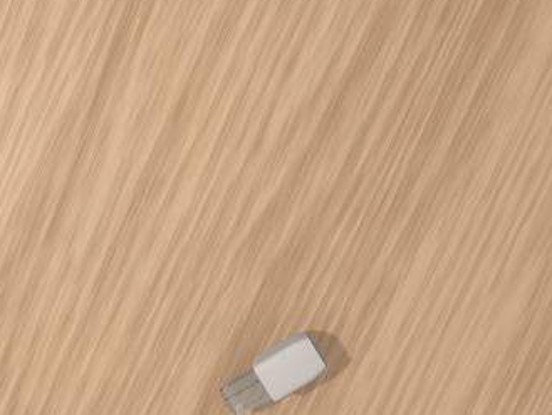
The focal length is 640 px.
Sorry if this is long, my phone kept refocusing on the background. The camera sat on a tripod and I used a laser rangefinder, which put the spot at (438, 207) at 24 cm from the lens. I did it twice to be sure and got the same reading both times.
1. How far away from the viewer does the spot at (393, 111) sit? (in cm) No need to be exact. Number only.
24
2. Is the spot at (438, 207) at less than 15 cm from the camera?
No
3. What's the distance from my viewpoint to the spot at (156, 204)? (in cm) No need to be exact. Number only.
24
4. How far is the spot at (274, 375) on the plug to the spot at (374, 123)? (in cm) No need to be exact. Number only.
10
